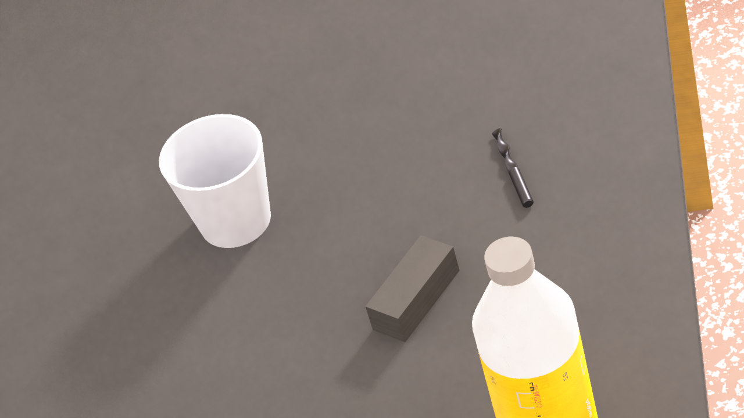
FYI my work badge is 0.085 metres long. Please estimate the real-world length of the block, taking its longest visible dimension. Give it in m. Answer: 0.08
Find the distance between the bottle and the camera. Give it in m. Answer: 1.41
